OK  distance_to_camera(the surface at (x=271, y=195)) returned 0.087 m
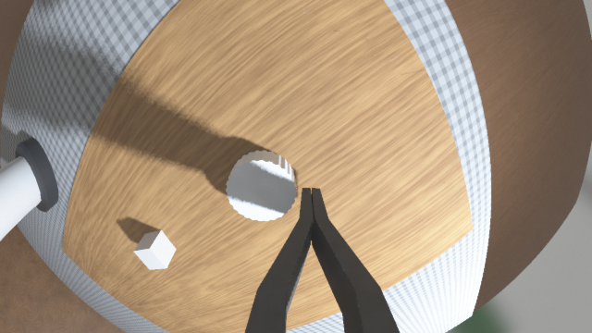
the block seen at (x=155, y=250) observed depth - 0.097 m
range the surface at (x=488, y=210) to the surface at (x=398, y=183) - 0.109 m
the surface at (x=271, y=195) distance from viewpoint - 0.087 m
